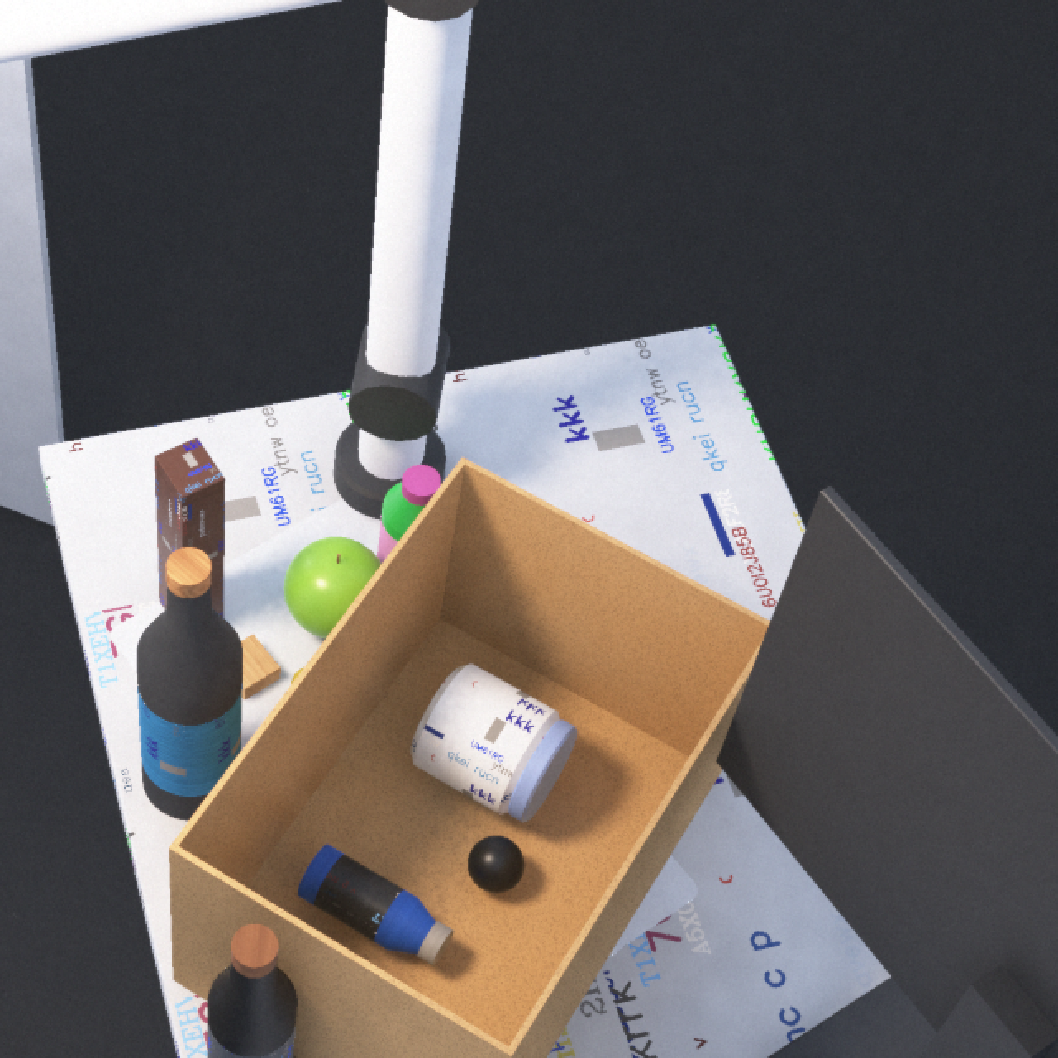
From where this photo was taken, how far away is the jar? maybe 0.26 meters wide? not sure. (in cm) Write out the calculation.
Physical size ~ 11.0 cm
Opposite edges: (428, 705), (556, 778)
Size in the image = sqrt((556 - 428)**2 + (778 - 705)**2) = 147 px
Focal length ~ 2330 px
Distance = focal length * physical size / size in the image = 2330 * 11.0 / 147 = 174.4 cm
